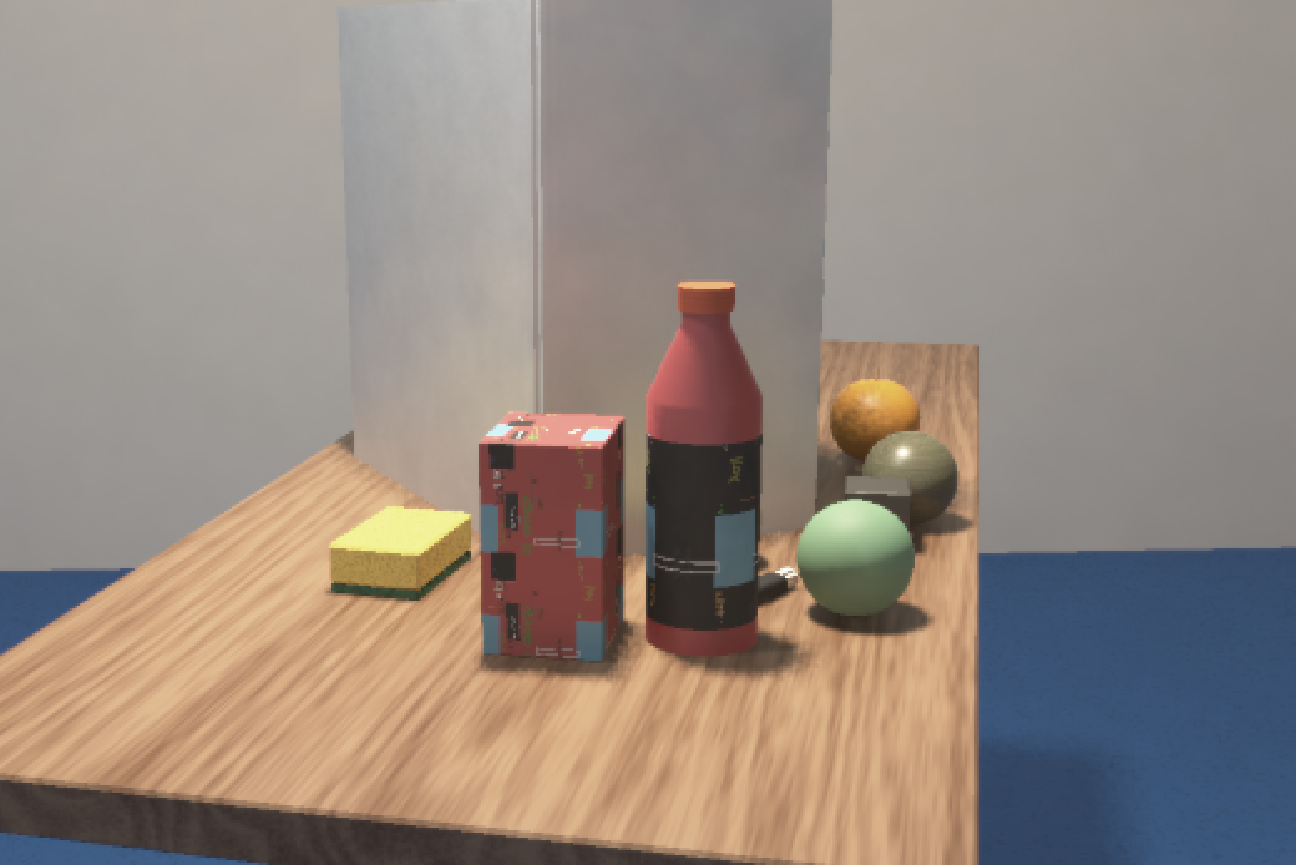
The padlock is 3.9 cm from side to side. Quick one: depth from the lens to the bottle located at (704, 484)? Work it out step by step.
True size ≈ 5.9 cm
Opposite edges: (646, 468), (758, 468)
Size in the image = 758 - 646 = 112 px
Focal length ≈ 1700 px
Depth = focal length * true size / size in the image = 1700 * 5.9 / 112 = 89.6 cm
